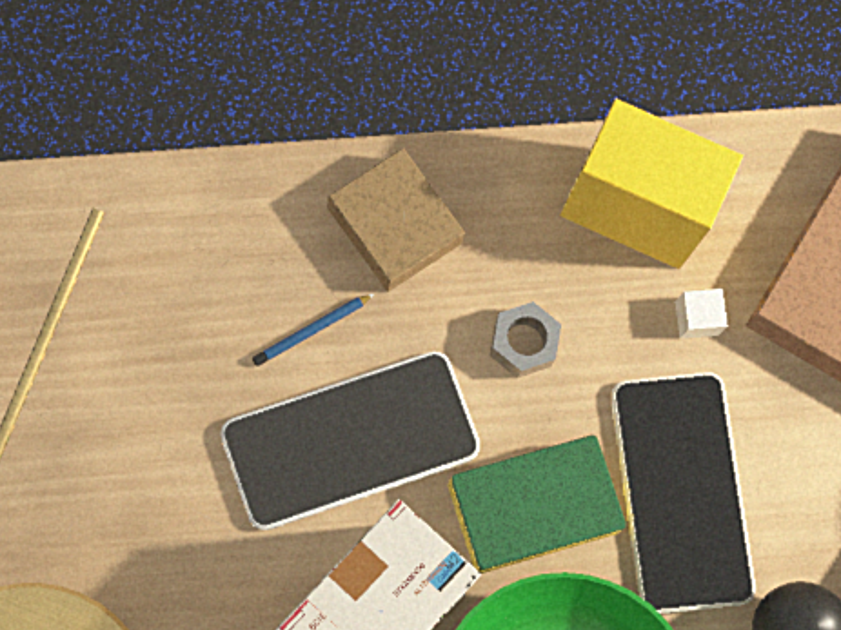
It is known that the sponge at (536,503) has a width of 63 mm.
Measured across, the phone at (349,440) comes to 74 mm.
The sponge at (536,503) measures 63 mm across.
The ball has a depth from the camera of 1108 mm.
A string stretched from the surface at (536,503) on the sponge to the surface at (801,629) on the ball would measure 174 mm.
